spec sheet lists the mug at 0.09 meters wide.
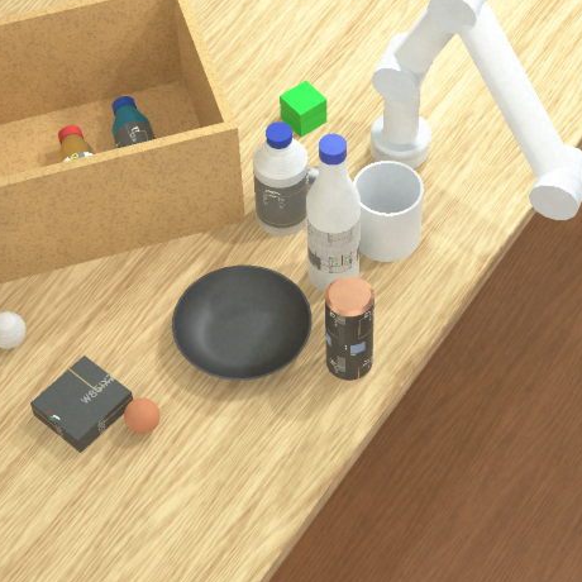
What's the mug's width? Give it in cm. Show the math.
Actual size = 9.0 cm, as given
Answer: 9.0 cm
